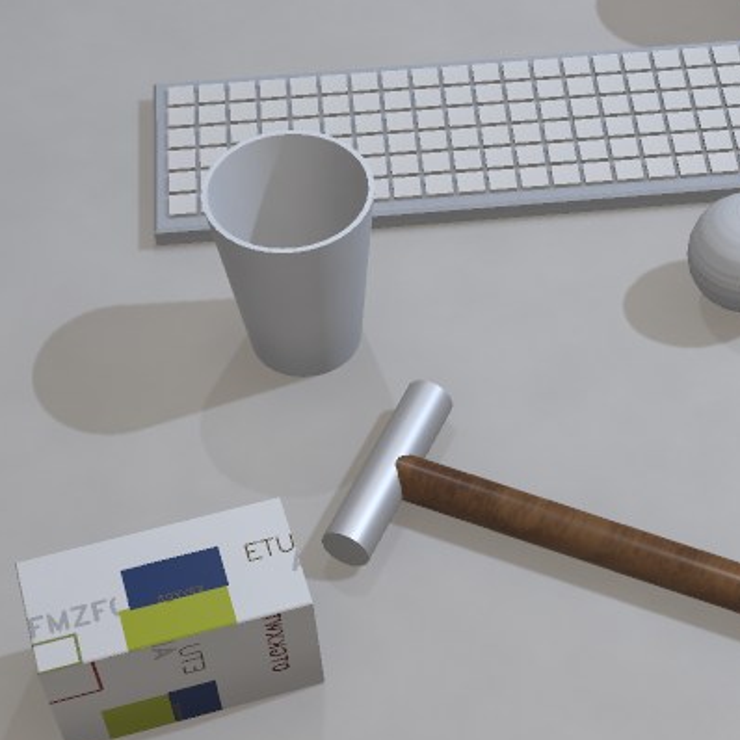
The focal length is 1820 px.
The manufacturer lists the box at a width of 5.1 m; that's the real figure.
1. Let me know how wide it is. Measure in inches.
About 5.1 inches, going by the photo. Is 5.1 m a typo?
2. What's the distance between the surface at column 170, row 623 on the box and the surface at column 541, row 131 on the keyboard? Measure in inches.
17.2 inches
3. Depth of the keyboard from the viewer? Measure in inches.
43.8 inches
